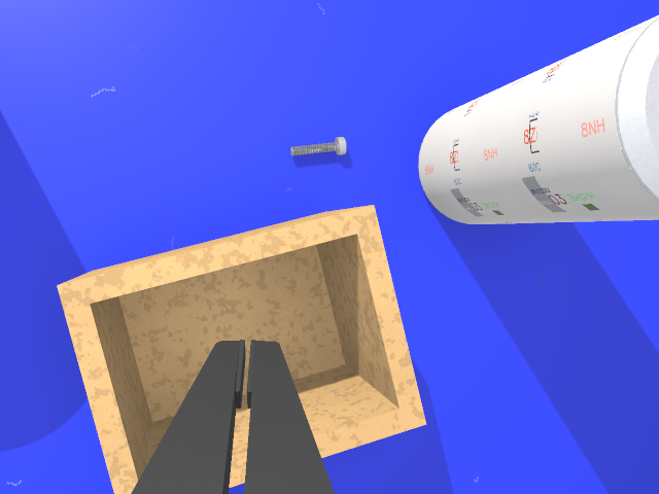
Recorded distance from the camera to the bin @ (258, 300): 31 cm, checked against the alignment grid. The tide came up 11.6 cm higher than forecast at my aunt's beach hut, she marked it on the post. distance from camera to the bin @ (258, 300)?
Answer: 31 cm
